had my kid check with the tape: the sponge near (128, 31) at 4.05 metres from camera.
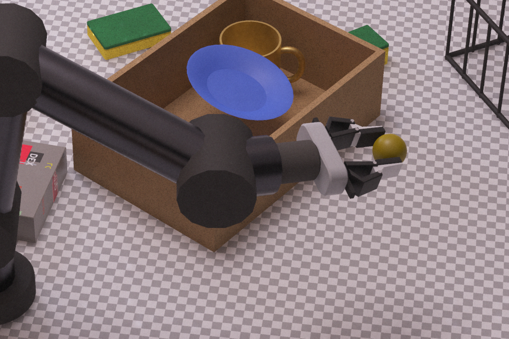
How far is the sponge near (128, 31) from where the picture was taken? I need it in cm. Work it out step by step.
Distance from the camera ≈ 405.0 cm (as stated)
Answer: 405.0 cm
